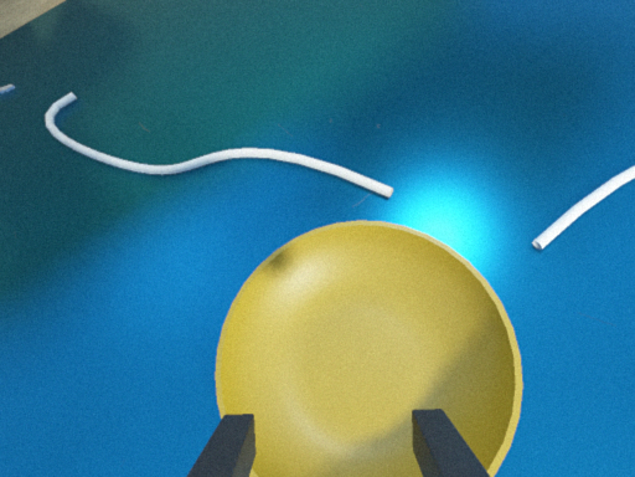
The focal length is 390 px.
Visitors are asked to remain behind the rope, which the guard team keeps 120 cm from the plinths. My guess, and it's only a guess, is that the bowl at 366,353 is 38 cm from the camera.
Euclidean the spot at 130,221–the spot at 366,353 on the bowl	20.7 cm
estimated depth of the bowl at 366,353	22.7 cm
